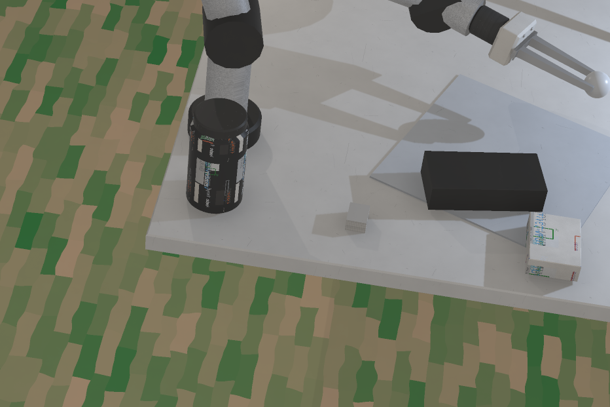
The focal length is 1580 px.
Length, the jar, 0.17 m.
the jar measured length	0.17 m
